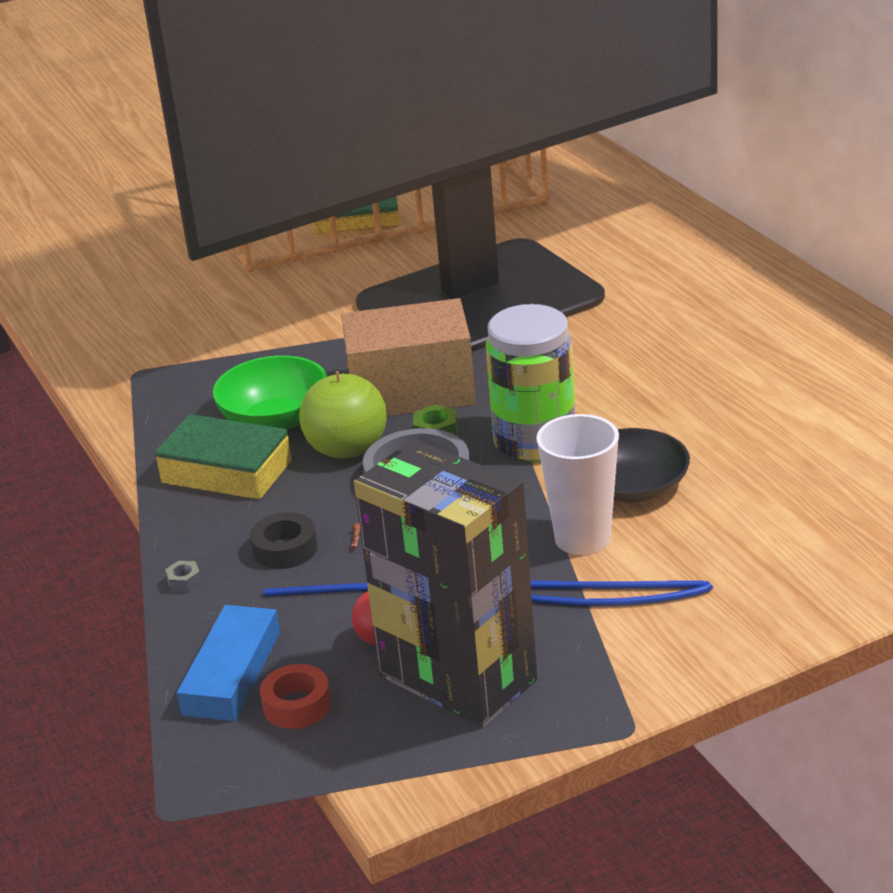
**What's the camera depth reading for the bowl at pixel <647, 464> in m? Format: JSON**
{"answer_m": 1.6}

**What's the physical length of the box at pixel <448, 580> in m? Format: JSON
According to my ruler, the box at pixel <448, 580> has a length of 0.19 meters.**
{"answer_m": 0.19}

